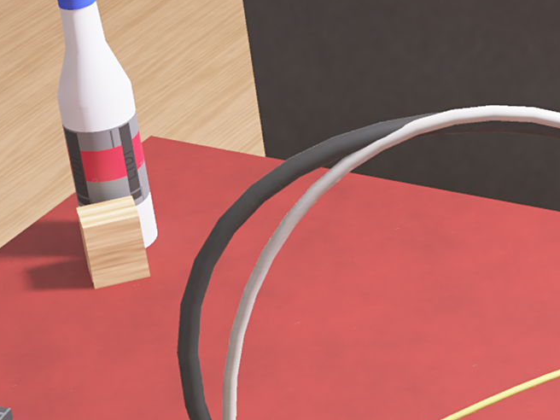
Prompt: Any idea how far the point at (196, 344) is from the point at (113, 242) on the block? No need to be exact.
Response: approx. 39 centimeters

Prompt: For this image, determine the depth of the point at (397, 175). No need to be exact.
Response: approx. 194 centimeters

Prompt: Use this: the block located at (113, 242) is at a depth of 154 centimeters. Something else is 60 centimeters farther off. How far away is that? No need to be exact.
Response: 214 centimeters

